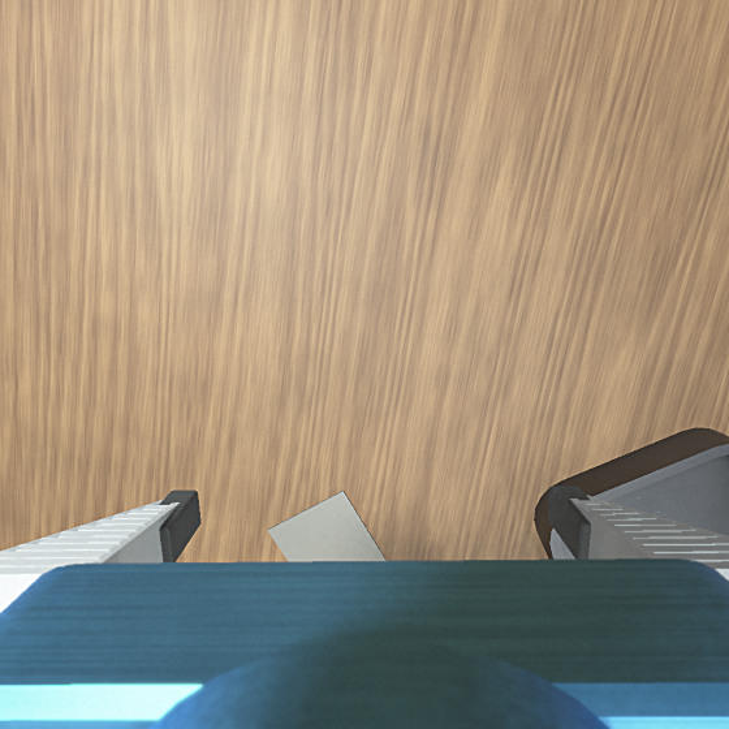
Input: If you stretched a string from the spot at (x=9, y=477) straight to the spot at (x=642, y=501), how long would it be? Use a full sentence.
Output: The spot at (x=9, y=477) and the spot at (x=642, y=501) are 0.473 m apart.
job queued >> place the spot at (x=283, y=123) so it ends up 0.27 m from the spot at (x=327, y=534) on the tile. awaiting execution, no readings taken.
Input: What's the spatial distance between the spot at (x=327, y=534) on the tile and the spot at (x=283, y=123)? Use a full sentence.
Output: Between the spot at (x=327, y=534) on the tile and the spot at (x=283, y=123), the distance is 0.29 m.
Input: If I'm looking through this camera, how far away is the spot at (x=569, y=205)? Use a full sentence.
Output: The camera is separated from the spot at (x=569, y=205) by 0.293 m.
